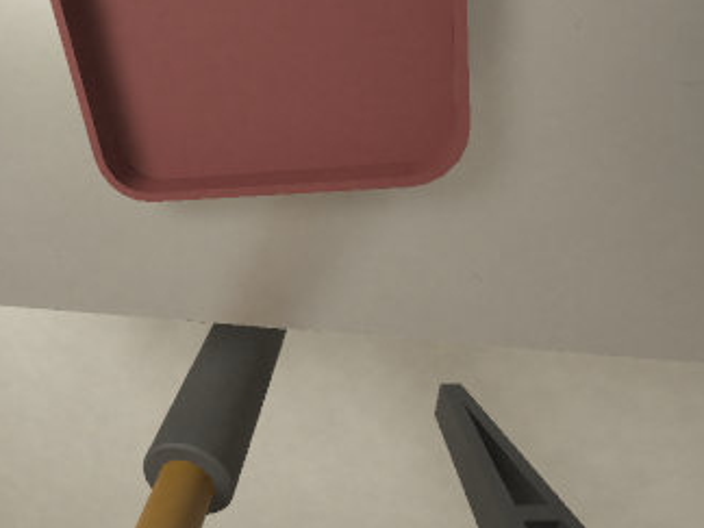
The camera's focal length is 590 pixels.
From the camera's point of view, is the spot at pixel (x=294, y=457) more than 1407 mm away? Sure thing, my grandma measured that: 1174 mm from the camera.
no
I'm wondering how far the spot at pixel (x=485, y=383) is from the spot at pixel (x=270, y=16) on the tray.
854 mm
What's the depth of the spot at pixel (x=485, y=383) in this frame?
1035 mm
